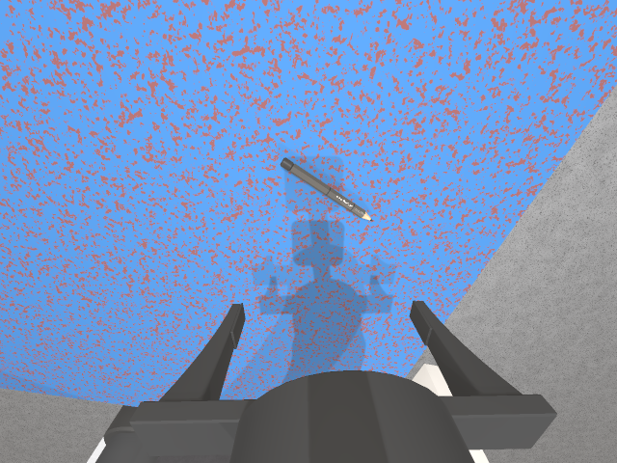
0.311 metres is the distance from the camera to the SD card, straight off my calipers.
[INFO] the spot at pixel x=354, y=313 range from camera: 0.241 metres
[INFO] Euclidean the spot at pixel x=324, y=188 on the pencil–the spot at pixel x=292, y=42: 0.092 metres
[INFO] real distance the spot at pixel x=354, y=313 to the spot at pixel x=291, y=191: 0.143 metres
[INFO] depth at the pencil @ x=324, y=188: 0.175 metres
